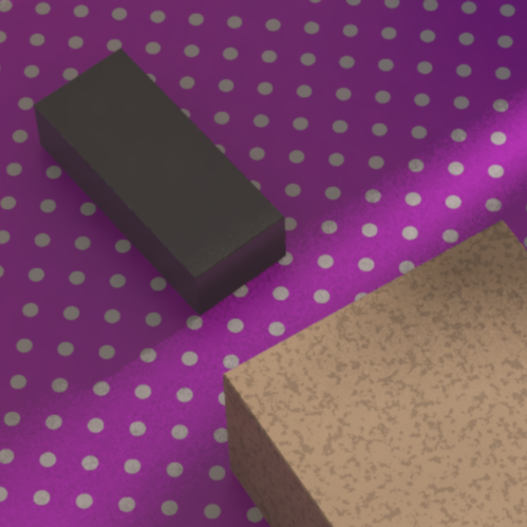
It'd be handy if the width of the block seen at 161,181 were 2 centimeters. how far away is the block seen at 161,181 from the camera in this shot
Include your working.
True span ≈ 5.7 cm
Endpoints: (113, 223), (206, 136)
Span in the image = √((206 - 113)² + (223 - 136)²) = 127 px
Focal length ≈ 2600 px
Depth = focal length · true span / span in the image = 2600 · 5.7 / 127 = 116.7 cm
